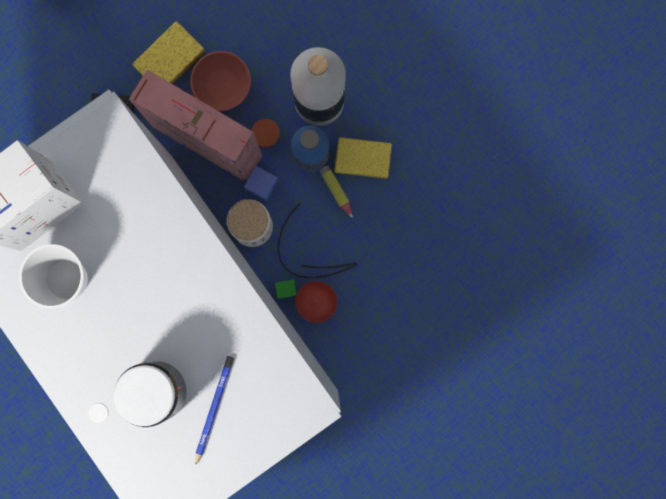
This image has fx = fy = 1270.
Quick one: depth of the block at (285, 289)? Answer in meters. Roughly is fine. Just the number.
2.2
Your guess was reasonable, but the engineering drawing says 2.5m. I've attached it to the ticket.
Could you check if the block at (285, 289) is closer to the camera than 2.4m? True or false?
False
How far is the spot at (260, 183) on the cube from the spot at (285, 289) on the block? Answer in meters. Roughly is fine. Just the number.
0.2
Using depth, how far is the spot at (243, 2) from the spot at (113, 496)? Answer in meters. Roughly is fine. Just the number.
1
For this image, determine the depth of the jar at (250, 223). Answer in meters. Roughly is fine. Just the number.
2.4
